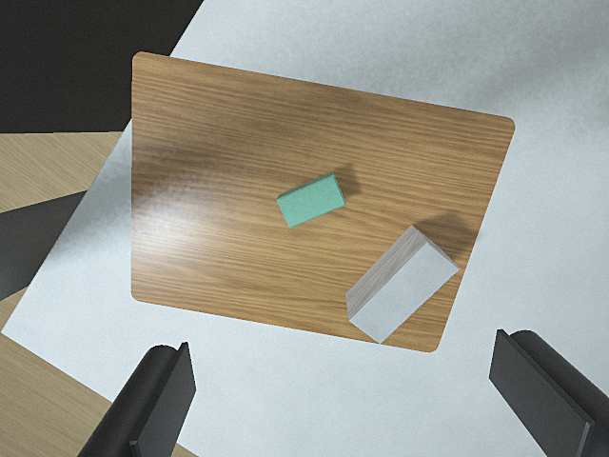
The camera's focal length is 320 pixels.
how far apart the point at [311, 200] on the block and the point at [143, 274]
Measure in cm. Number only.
19.5
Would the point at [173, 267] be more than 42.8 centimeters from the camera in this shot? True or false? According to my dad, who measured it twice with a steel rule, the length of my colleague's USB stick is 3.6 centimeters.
false
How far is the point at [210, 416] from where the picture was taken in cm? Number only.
38.4
